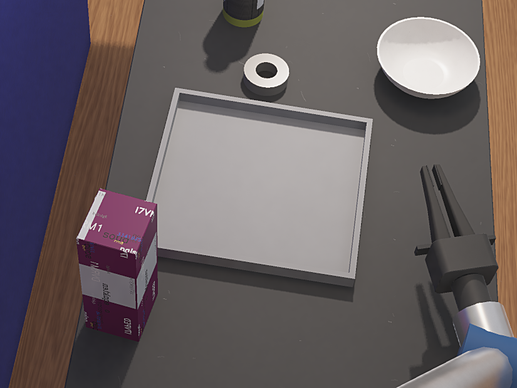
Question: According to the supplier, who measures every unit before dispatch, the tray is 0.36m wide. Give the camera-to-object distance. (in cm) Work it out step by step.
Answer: True size ≈ 36.0 cm (as stated)
Opposite edges: (154, 170), (363, 203)
Size in pixels = sqrt((363 - 154)^2 + (203 - 170)^2) = 212 px
Focal length ≈ 1130 px
Depth = focal length * true size / size in pixels = 1130 * 36.0 / 212 = 191.9 cm
